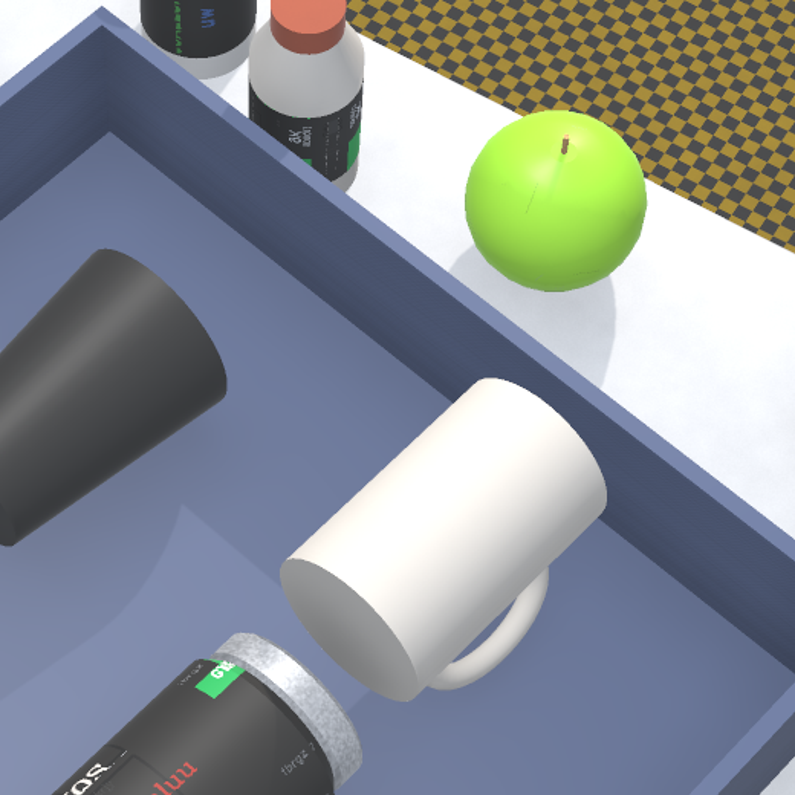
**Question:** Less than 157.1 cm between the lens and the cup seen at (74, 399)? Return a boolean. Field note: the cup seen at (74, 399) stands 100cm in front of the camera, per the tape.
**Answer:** True

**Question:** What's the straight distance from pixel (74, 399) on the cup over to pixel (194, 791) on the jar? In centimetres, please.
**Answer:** 16.5 cm

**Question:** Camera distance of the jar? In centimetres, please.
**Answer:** 91.8 cm

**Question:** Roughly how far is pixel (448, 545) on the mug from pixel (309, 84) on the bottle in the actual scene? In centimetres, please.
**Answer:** 22.1 cm

